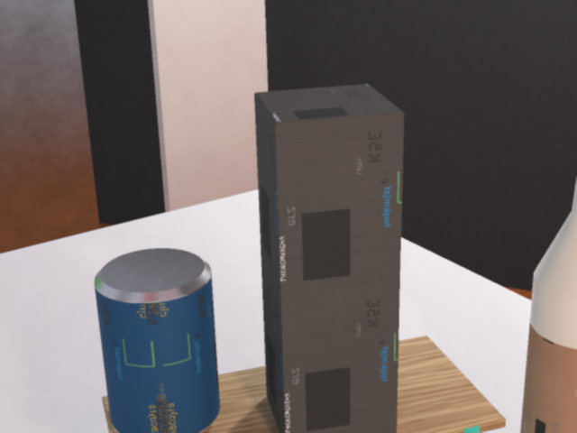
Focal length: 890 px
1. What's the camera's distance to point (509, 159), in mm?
It's roughly 2734 millimetres from the lens.
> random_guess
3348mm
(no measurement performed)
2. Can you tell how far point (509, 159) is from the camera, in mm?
Approximately 2734 millimetres.
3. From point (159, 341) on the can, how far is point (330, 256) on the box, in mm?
approx 118 millimetres
